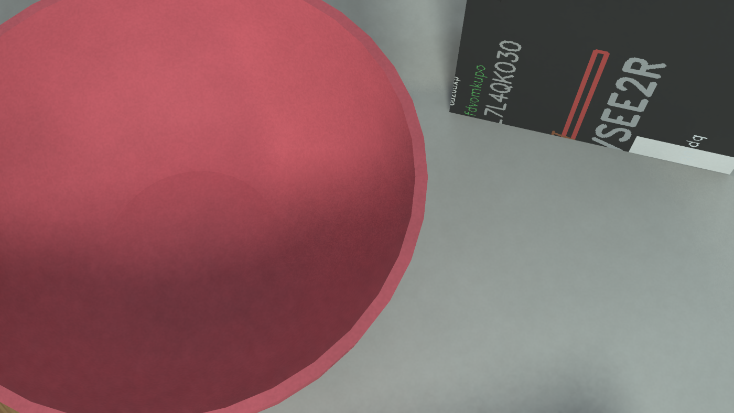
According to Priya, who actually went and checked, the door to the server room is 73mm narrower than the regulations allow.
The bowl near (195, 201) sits 266mm from the camera.
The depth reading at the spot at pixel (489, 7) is 236mm.
